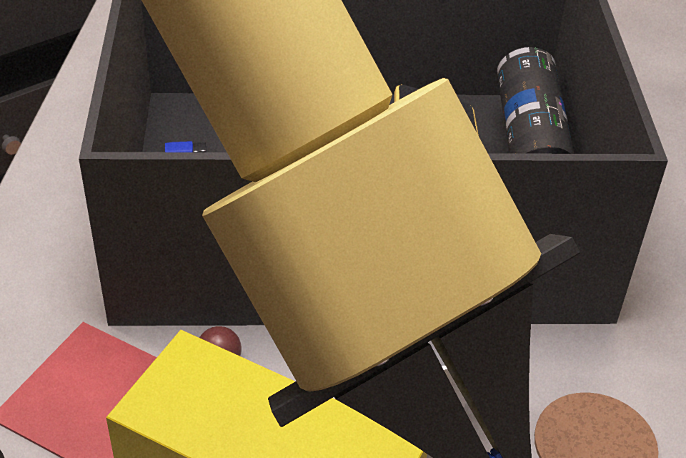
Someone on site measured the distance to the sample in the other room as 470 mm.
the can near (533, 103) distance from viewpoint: 933 mm
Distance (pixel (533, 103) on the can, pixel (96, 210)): 385 mm
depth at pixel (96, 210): 766 mm
